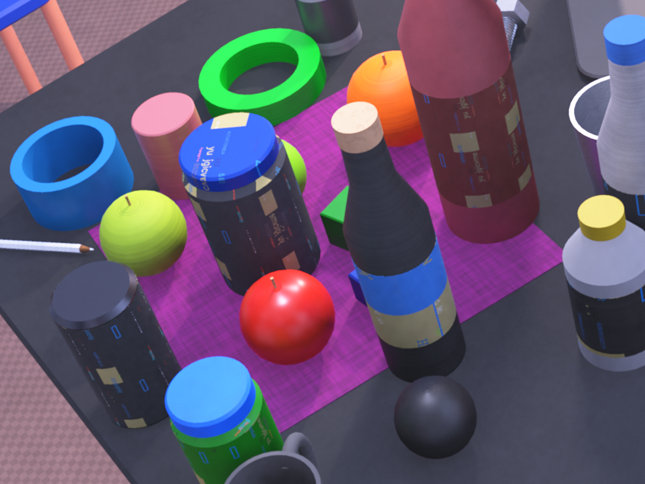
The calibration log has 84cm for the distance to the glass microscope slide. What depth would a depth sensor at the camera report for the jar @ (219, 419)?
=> It's 91.3cm away.
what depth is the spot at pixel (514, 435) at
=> Close to 100.3cm.
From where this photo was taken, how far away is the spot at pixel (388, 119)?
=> 119.7cm from the camera.
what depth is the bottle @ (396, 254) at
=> 96.2cm or so.
